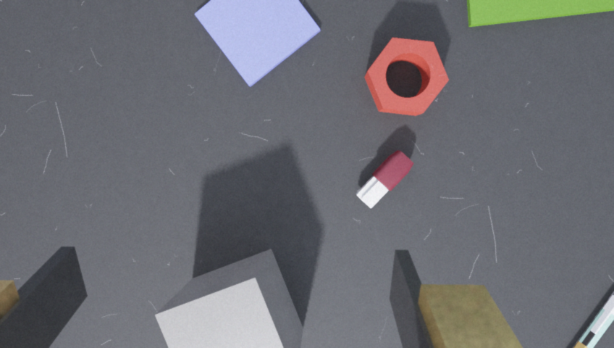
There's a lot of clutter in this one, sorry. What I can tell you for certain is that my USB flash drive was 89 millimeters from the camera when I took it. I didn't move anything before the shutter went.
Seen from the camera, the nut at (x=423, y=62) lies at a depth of 224 millimeters.
